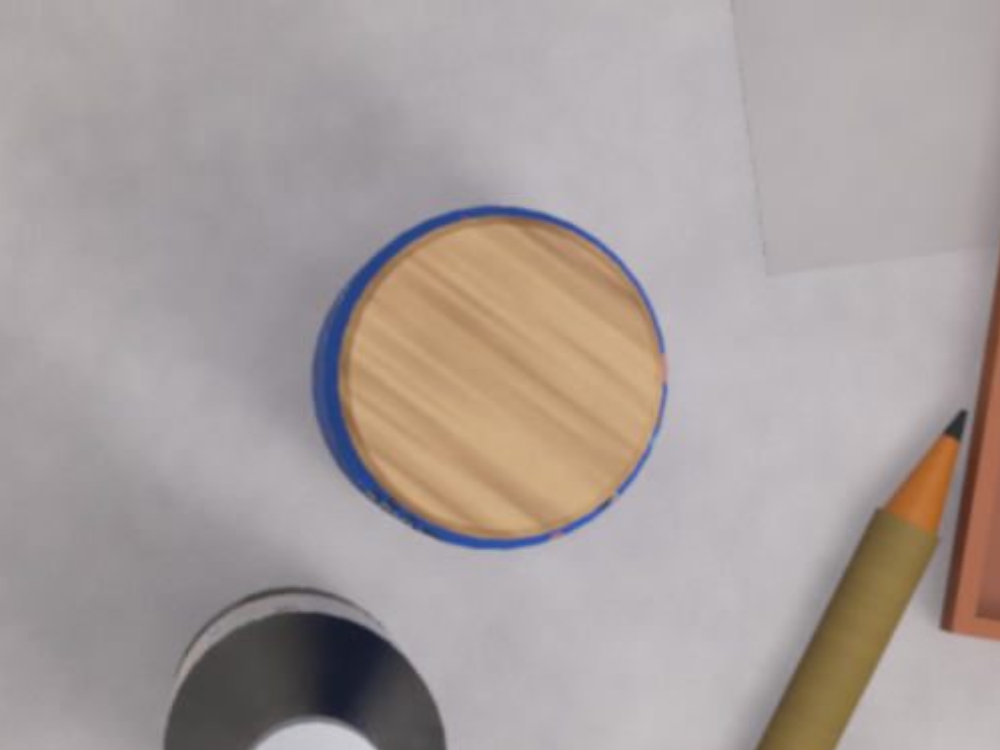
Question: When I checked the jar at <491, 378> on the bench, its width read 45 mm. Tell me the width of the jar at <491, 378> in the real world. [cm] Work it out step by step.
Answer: True size ≈ 4.5 cm, as given
So the width is 4.5 cm.
